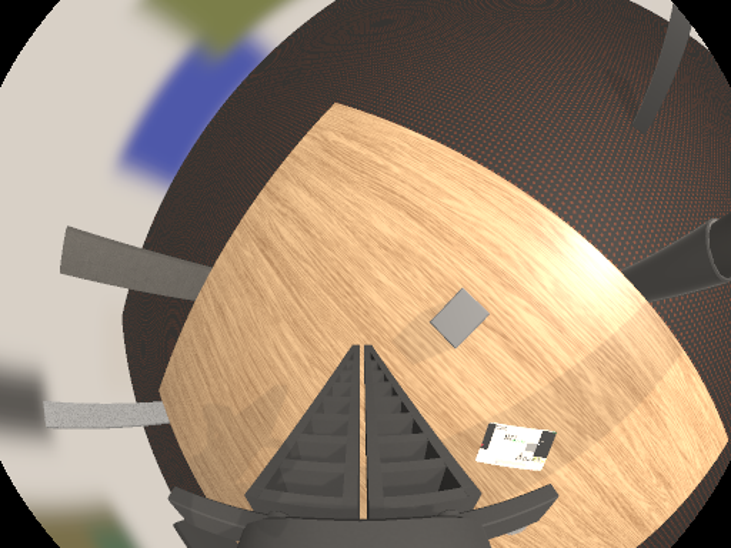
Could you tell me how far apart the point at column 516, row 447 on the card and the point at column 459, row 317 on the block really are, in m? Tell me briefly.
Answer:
About 0.176 m apart.
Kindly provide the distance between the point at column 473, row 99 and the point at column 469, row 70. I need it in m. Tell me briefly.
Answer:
About 0.311 m.
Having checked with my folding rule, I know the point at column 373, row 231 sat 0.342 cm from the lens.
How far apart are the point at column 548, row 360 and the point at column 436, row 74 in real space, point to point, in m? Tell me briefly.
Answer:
That's roughly 1.792 m.
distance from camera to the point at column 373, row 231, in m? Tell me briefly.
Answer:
Roughly 0.342 m. The 0.342 cm figure must have the wrong number or unit.
